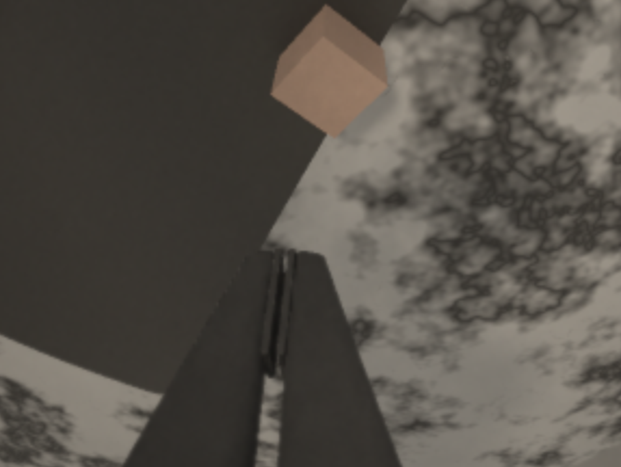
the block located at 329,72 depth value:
6.3 inches
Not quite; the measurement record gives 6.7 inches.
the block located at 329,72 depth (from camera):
6.7 inches
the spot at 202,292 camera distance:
11.8 inches
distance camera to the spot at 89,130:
8.9 inches
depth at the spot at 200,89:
8.2 inches
